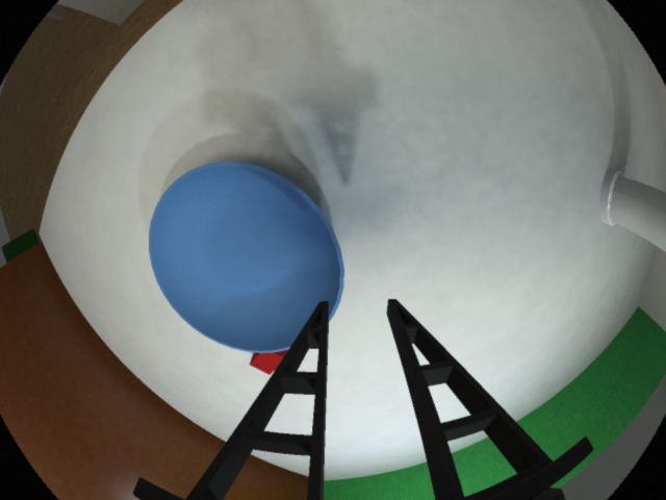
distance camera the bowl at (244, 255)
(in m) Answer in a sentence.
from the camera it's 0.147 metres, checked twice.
The depth is 0.147 metres.
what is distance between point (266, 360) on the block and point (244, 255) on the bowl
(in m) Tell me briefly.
0.095 metres
